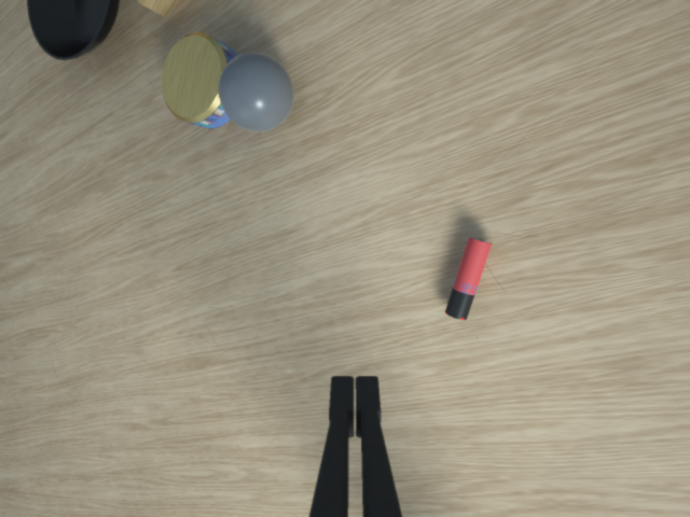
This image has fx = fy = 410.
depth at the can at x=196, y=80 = 395 mm
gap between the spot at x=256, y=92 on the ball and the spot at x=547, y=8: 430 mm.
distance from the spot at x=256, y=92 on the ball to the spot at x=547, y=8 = 430 mm
